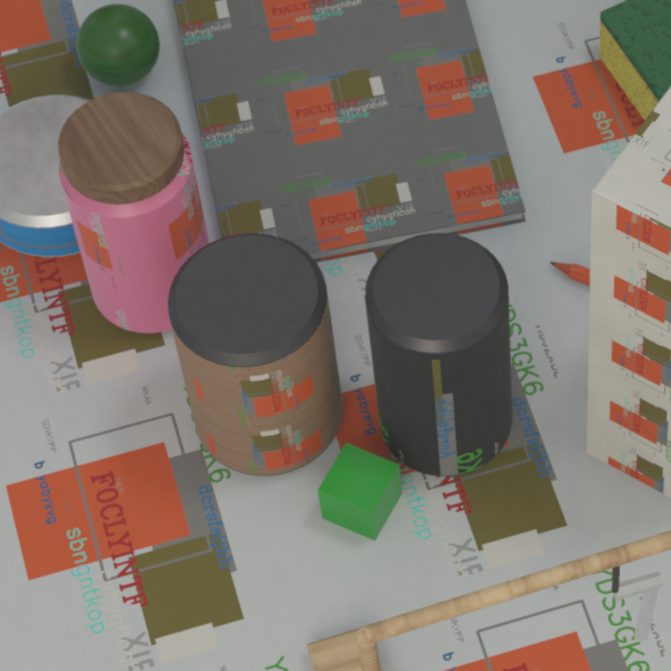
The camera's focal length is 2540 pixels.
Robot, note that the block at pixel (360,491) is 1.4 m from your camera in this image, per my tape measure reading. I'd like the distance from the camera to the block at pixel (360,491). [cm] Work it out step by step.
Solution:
Distance = 140.0 cm (from the question)
There's nothing to calculate: the depth is 140.0 cm.
